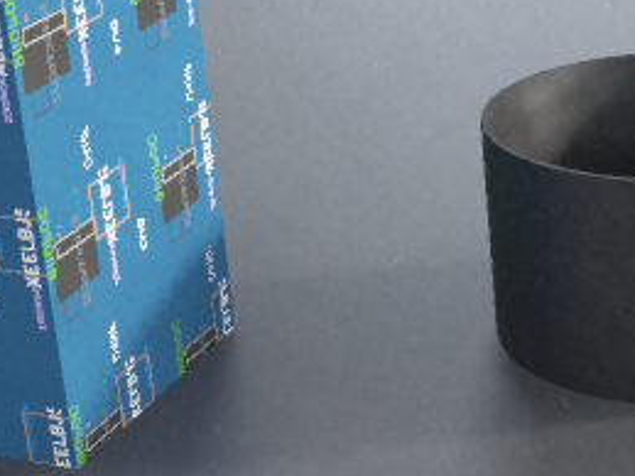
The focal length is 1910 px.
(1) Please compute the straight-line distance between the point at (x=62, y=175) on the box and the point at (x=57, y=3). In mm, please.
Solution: 75 mm
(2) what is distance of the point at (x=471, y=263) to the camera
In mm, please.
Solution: 1076 mm
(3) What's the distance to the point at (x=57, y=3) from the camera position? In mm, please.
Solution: 842 mm
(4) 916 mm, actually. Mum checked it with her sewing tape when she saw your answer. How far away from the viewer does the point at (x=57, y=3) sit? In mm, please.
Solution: 916 mm
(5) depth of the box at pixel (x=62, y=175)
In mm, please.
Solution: 932 mm
